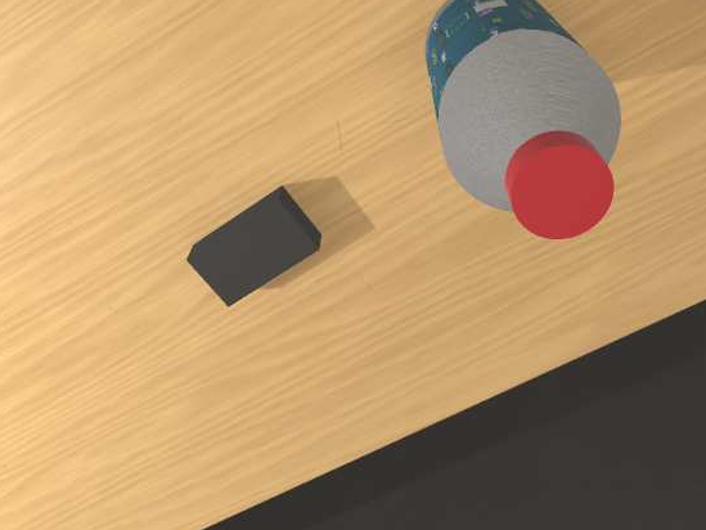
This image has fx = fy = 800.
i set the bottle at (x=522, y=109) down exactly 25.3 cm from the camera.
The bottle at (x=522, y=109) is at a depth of 25.3 cm.
